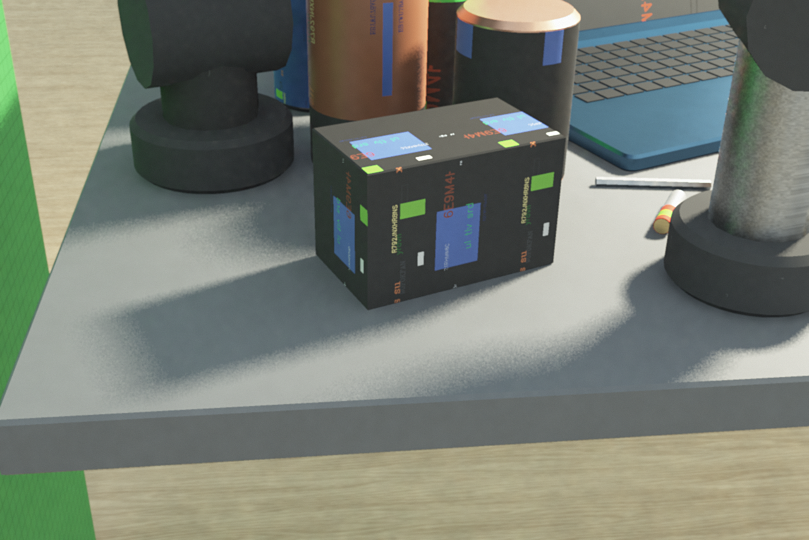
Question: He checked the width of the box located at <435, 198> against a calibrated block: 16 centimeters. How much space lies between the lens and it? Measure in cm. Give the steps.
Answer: Actual size = 16.0 cm (as stated)
Endpoints: (315, 223), (560, 182)
Apparent size = sqrt((560 - 315)^2 + (223 - 182)^2) = 248 px
Focal length: about 1020 px
Depth = focal length * actual size / apparent size = 1020 * 16.0 / 248 = 65.8 cm
